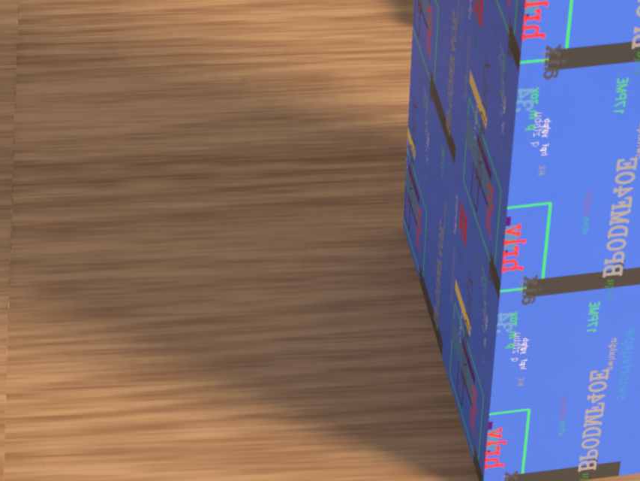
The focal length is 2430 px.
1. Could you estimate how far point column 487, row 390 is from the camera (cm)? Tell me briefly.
The depth is 54.3 centimeters.
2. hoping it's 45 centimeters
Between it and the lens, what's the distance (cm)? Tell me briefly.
It's roughly 54.3 centimeters from the lens.
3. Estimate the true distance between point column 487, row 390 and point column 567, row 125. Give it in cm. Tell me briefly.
About 7.9 centimeters.
